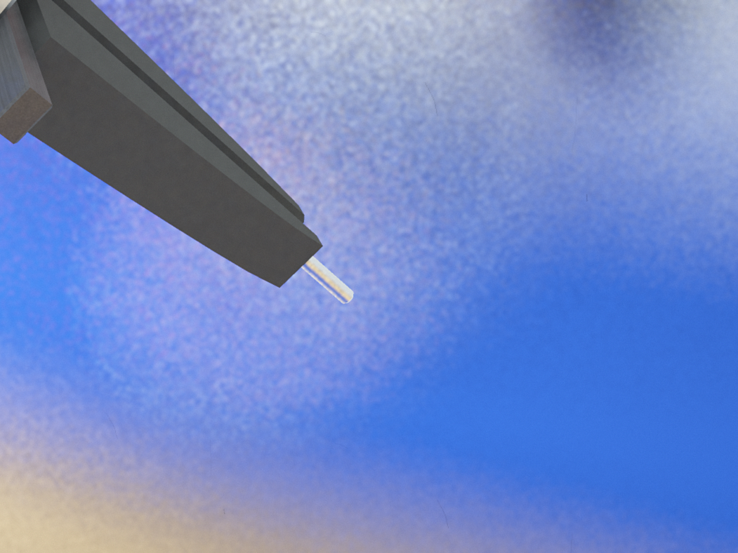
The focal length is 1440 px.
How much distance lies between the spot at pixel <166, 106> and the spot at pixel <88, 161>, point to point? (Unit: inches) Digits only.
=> 1.2
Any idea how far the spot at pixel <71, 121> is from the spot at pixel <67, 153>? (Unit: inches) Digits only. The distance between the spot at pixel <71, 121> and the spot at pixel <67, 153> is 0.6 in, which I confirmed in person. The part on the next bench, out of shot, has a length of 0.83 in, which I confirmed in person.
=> 0.6
